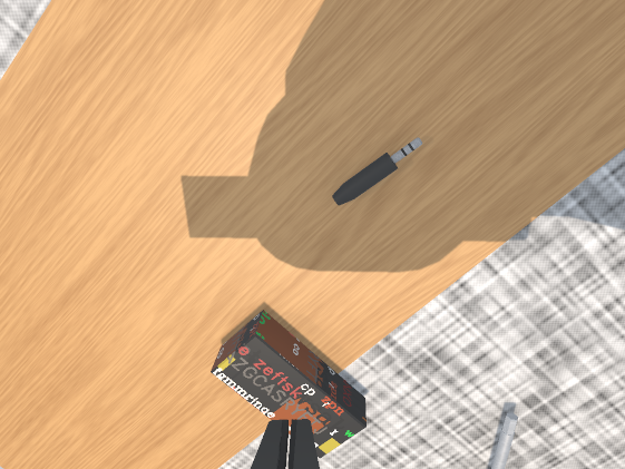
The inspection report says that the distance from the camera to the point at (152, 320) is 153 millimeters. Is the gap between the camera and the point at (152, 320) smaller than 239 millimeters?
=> Yes.
